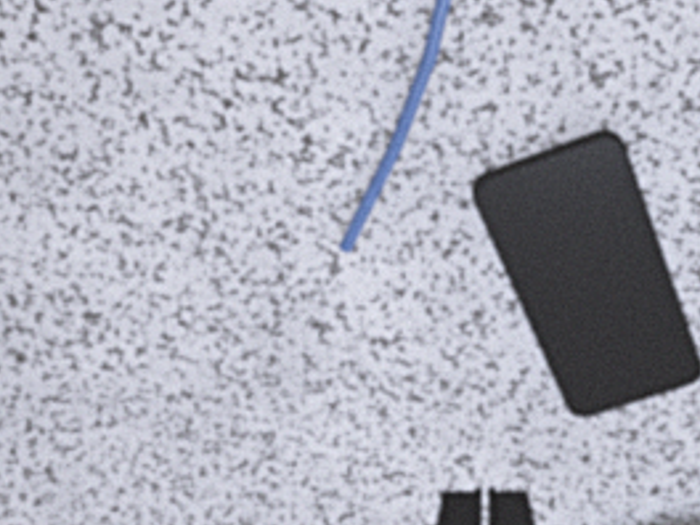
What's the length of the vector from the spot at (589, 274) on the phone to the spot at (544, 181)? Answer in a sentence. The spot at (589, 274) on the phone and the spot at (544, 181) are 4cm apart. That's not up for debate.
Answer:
The distance from the spot at (589, 274) on the phone to the spot at (544, 181) is 4cm.
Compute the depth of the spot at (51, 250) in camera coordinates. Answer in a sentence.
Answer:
The spot at (51, 250) sits 35.2cm from the camera.
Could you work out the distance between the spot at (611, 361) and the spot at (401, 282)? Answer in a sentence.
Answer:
The 3D distance between the spot at (611, 361) and the spot at (401, 282) comes to 8.2cm.
